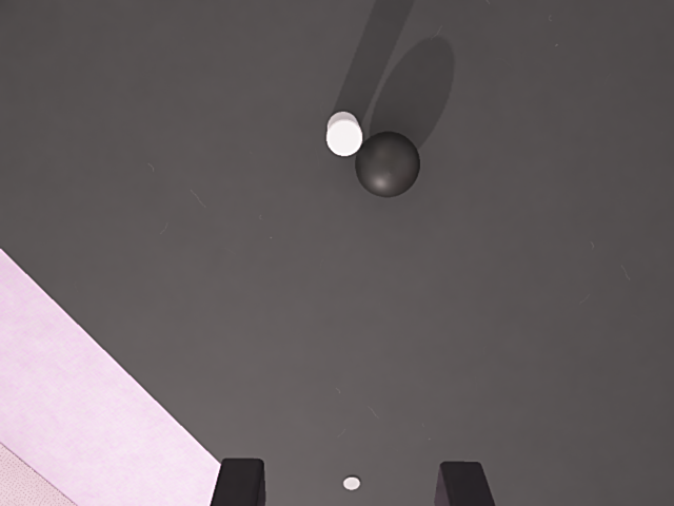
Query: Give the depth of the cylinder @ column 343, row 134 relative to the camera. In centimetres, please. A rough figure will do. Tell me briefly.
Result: Around 38 cm.
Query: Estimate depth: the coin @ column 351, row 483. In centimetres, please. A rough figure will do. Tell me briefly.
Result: Roughly 59 cm.
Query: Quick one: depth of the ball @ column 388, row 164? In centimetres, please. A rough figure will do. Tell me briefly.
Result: Looks like 39 cm.
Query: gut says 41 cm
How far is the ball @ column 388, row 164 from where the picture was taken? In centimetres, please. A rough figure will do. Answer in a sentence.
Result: It's about 39 cm away.
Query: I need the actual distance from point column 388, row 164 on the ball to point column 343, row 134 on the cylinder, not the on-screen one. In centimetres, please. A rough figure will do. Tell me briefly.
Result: Close to 4 cm.
